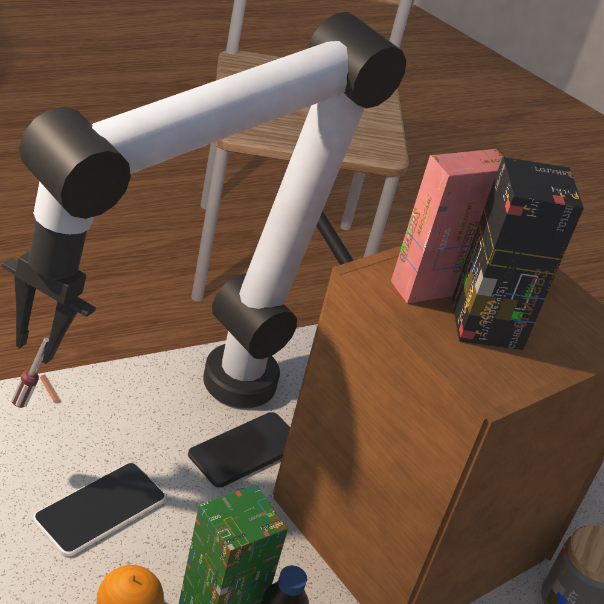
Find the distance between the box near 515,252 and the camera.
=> Somewhere near 114.2cm.
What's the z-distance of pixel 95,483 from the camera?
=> Roughly 146.3cm.
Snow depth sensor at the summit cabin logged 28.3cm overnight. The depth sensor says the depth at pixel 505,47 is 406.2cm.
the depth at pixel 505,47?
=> According to the information above, 406.2cm.
